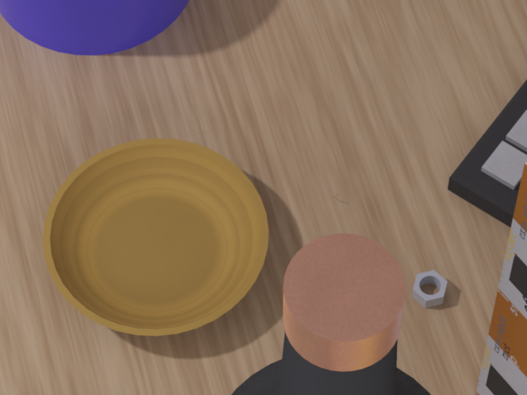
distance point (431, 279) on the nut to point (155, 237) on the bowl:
116 mm
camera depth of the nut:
828 mm
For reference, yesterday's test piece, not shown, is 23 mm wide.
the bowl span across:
93 mm
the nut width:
13 mm
